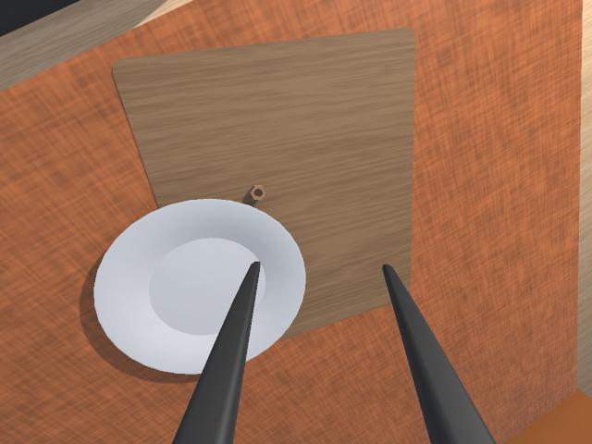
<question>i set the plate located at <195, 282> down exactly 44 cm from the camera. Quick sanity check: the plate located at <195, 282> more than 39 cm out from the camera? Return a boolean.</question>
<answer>True</answer>
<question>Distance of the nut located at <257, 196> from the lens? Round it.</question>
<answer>42 cm</answer>
